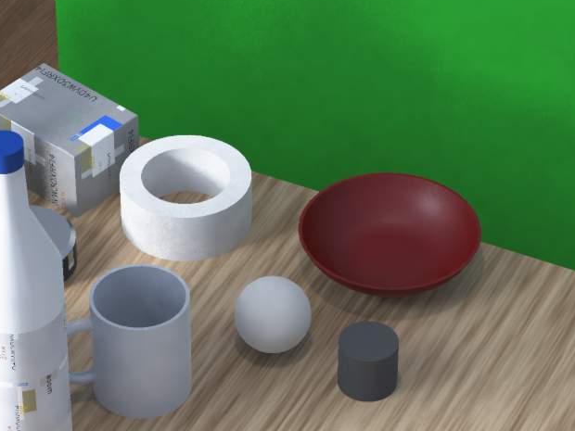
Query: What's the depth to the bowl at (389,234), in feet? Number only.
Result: 8
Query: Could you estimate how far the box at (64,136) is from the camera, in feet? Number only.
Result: 8
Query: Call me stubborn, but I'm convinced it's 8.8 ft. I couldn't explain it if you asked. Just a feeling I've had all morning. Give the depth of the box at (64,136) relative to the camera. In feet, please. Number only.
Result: 8
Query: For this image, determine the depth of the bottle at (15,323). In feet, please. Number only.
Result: 6.9
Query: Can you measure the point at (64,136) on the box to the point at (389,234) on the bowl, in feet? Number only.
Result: 1
